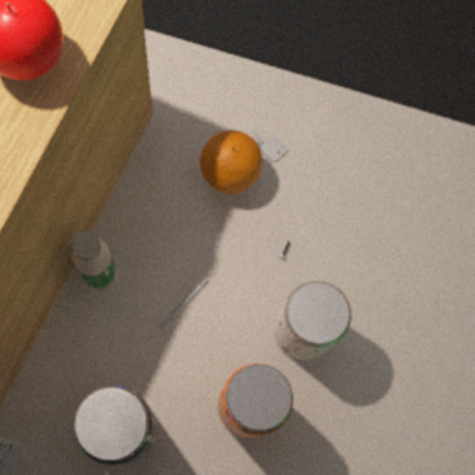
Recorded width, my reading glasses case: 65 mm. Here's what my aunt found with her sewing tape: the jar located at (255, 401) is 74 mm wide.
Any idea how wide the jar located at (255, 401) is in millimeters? 74 mm
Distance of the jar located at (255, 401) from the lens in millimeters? 720 mm
